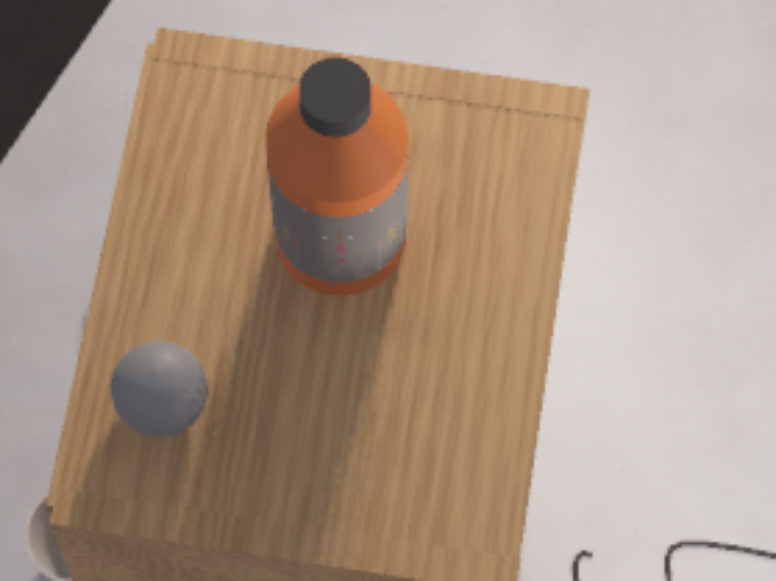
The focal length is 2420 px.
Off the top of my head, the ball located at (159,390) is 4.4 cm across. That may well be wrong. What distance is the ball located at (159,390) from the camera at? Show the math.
Physical span: about 4.1 cm
Endpoints: (112, 390), (207, 390)
Span in pixels = 207 - 112 = 95 px
Depth = focal length * physical span / span in pixels = 2420 * 4.1 / 95 = 104.4 cm
